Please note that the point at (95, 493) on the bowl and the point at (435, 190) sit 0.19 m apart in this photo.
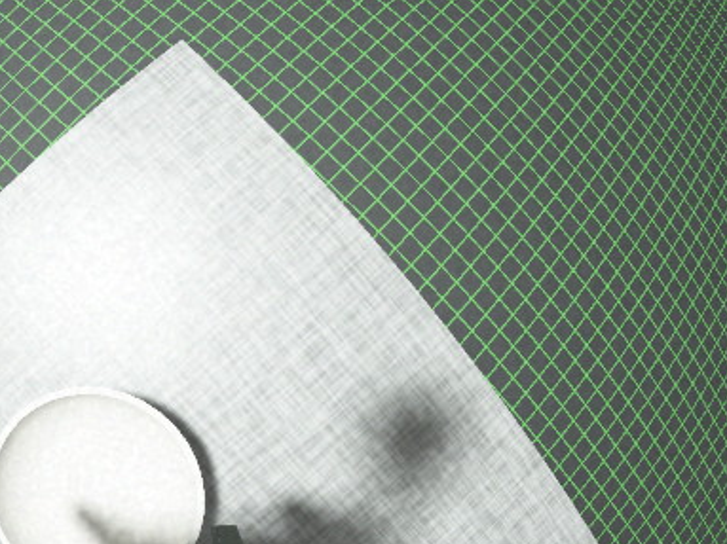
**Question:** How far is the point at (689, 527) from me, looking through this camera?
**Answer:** about 0.274 m

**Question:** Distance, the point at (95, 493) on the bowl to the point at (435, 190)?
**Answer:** 0.19 m

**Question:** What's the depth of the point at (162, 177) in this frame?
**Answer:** about 0.226 m

